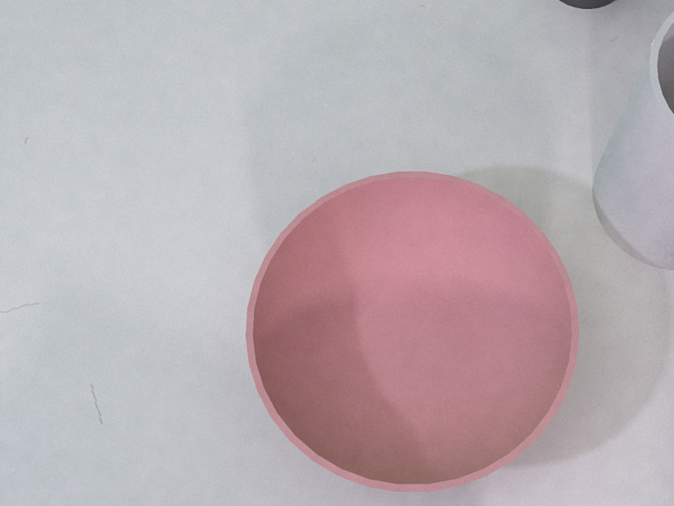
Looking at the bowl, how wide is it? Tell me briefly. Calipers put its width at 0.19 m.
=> In reality, the bowl is 0.19 m wide.
